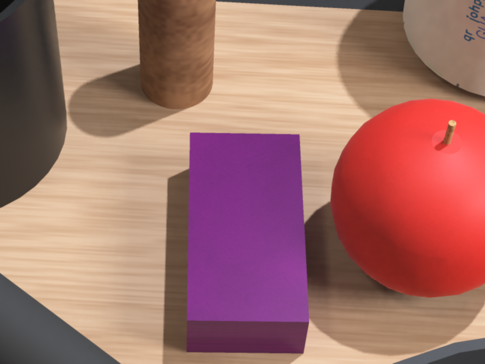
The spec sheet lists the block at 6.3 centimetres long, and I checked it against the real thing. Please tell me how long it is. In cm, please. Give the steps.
Actual size = 6.3 cm (as stated)
So the length is 6.3 cm.
